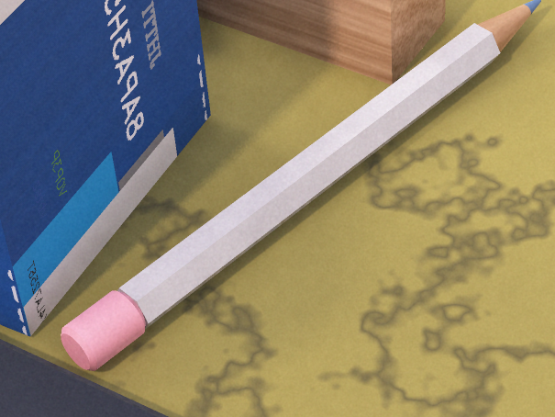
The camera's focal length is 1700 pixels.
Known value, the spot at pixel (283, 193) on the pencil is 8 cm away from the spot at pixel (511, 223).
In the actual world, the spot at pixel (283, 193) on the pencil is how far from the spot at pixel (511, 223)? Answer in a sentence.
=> The direct distance between the spot at pixel (283, 193) on the pencil and the spot at pixel (511, 223) works out to 8 cm.
